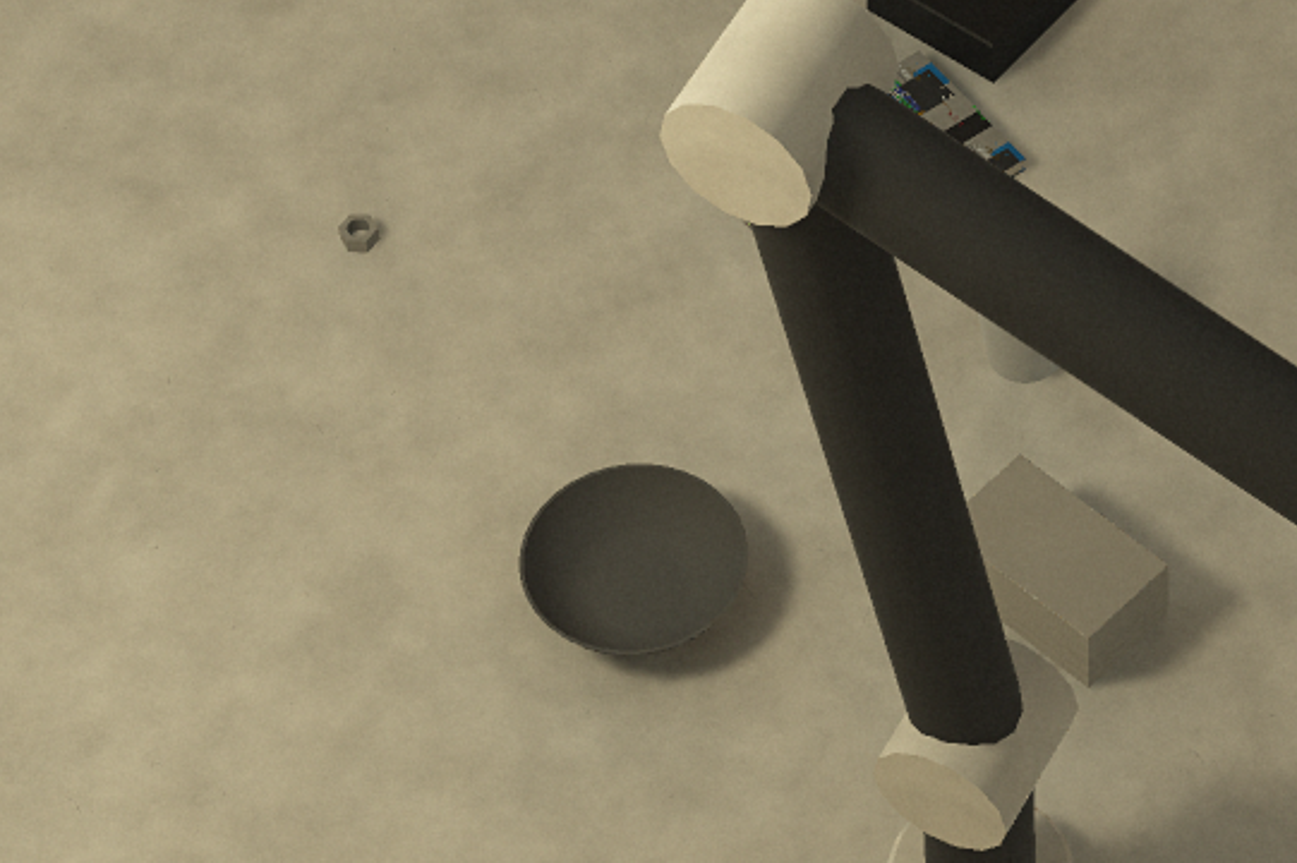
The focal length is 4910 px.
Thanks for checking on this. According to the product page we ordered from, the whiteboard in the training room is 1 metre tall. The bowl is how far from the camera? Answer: About 3.47 metres
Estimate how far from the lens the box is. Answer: About 3.39 metres
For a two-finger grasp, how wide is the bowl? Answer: About 0.15 metres
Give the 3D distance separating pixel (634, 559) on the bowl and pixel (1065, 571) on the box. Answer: About 0.32 metres
